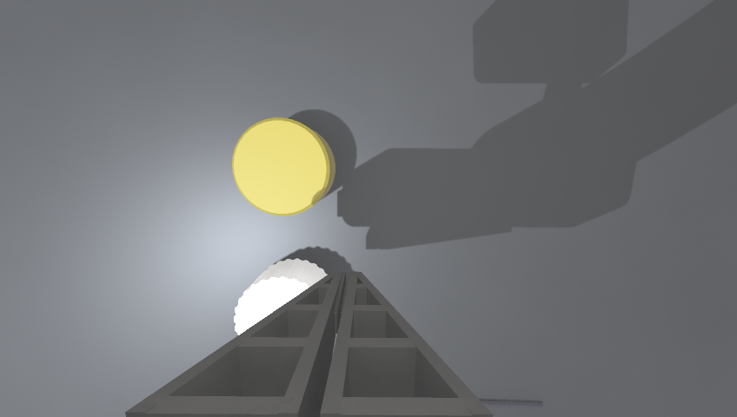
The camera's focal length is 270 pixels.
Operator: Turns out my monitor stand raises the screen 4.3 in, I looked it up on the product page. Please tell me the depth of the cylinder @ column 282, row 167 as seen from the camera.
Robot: 4.9 in.
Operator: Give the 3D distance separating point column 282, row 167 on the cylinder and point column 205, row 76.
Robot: 2.7 in.
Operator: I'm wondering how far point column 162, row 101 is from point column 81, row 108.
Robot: 1.7 in.
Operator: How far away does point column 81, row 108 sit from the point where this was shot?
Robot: 5.7 in.
